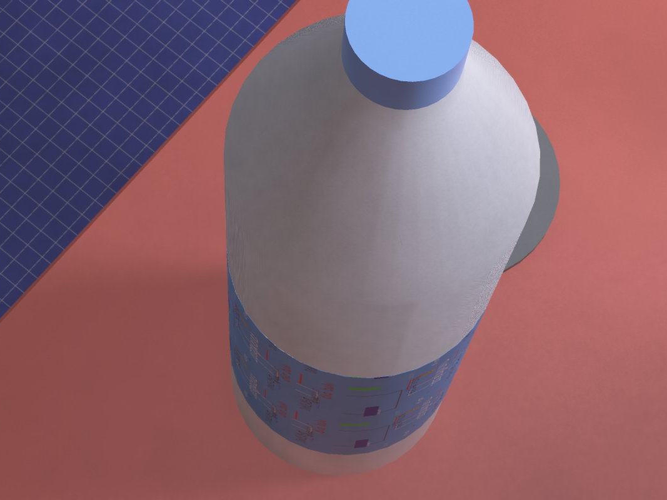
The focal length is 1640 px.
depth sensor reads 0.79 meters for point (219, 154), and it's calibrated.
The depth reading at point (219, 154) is 0.79 meters.
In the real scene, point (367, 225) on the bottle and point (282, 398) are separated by 0.181 meters, point to point.
